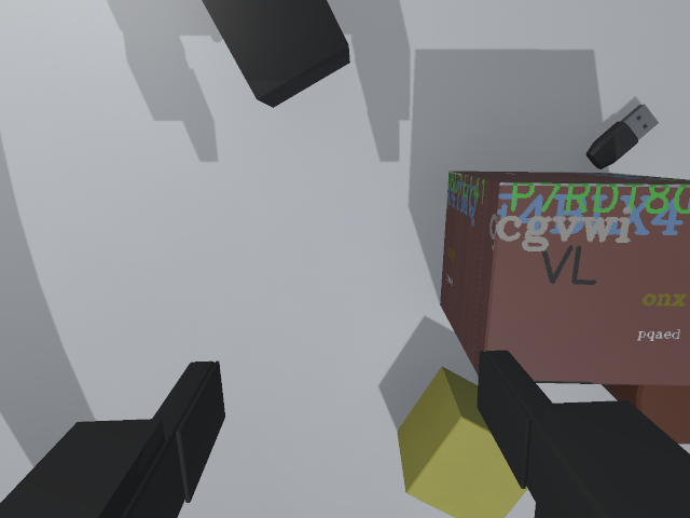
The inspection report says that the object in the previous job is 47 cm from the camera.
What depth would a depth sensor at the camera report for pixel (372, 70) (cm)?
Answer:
21.3 cm
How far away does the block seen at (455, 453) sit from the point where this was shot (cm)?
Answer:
20.7 cm
